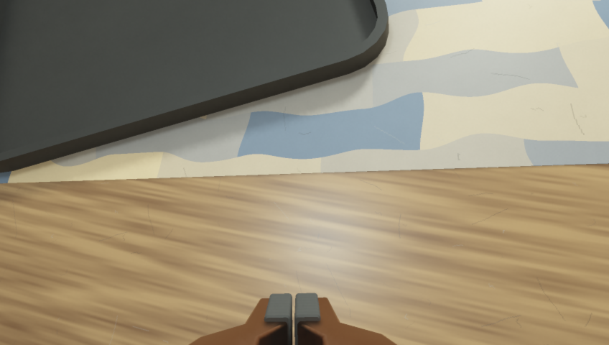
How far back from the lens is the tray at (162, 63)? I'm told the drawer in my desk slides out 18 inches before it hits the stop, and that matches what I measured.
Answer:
~11.2 inches
